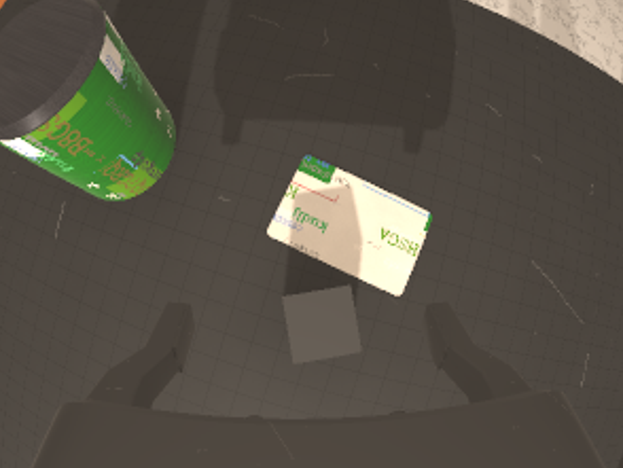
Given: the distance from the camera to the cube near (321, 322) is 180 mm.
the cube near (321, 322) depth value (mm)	180
